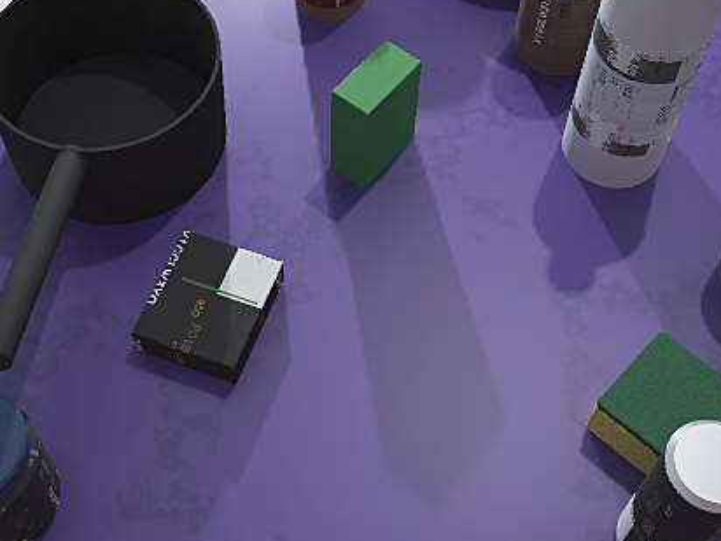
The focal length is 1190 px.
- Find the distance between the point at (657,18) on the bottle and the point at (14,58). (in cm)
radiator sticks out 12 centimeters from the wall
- 46.5 centimeters
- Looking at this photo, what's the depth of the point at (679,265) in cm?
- 86.2 centimeters
